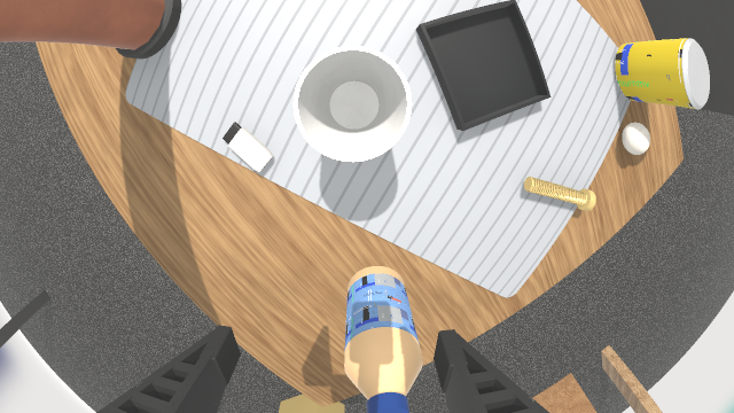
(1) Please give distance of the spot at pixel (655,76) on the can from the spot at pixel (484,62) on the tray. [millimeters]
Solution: 196 mm.
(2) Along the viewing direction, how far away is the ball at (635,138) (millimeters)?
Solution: 230 mm.
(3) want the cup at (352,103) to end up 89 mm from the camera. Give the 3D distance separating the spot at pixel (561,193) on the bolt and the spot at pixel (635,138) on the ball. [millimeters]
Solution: 128 mm.
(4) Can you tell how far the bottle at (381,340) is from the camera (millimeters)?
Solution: 202 mm.
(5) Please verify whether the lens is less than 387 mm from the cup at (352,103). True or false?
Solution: True.
